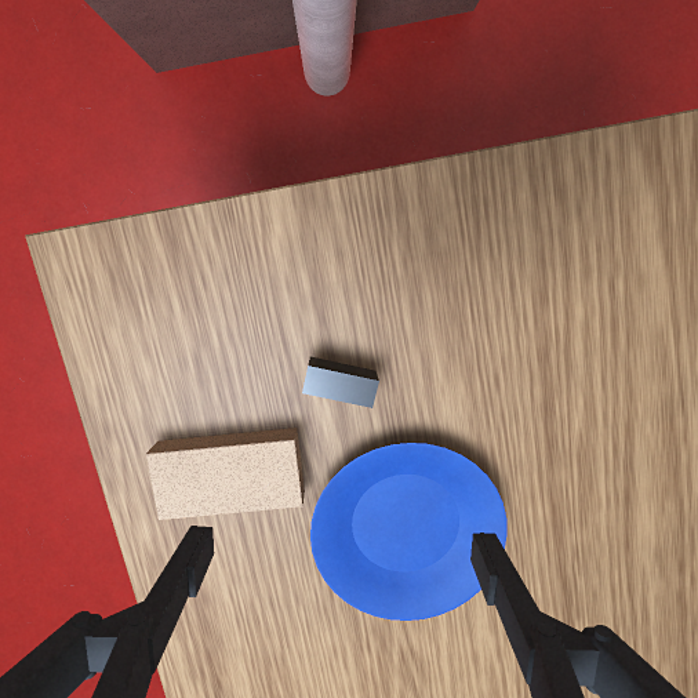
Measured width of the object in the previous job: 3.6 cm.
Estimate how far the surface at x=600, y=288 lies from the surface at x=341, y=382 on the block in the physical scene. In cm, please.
25.5 cm
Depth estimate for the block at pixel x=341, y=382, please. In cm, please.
44 cm
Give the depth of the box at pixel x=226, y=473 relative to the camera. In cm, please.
45.9 cm
